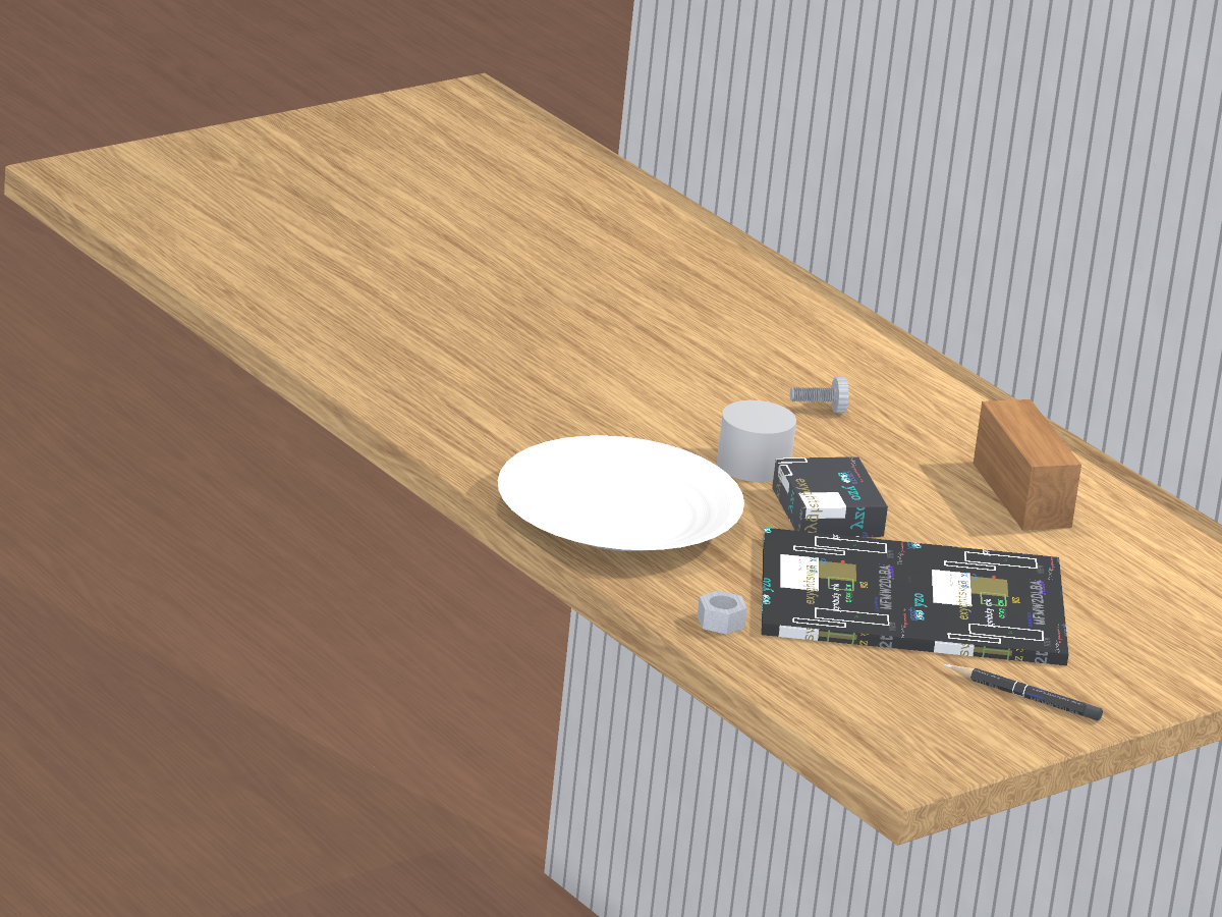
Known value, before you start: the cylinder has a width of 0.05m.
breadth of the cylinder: 0.05m
